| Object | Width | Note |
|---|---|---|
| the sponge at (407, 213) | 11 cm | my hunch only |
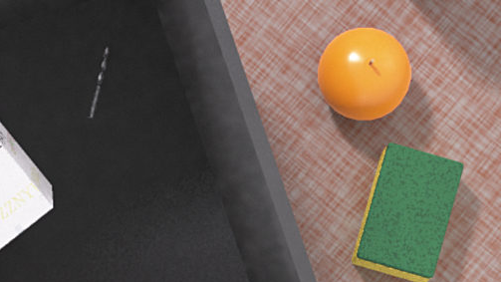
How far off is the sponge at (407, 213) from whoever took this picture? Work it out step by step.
True size ≈ 6.0 cm
Edges: (367, 202), (447, 224)
Apparent size = √((447 - 367)² + (224 - 202)²) = 83 px
Focal length ≈ 2430 px
Depth = focal length × true size / apparent size = 2430 × 6.0 / 83 = 175.7 cm
